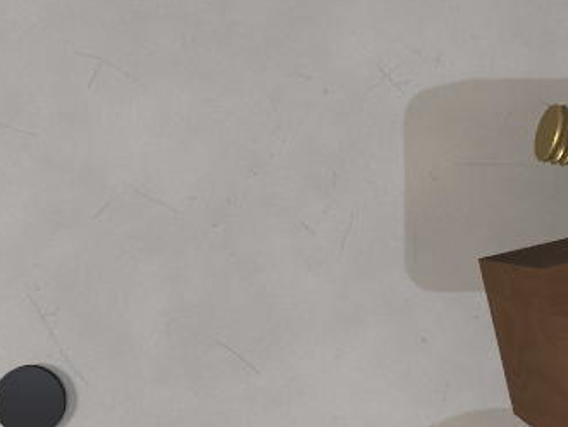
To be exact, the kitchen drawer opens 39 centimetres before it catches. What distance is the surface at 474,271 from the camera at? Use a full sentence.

Seen from the camera, the surface at 474,271 lies at a depth of 17.5 centimetres.

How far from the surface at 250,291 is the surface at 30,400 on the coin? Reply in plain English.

Straight-line distance, the surface at 30,400 on the coin to the surface at 250,291: 6.2 centimetres.

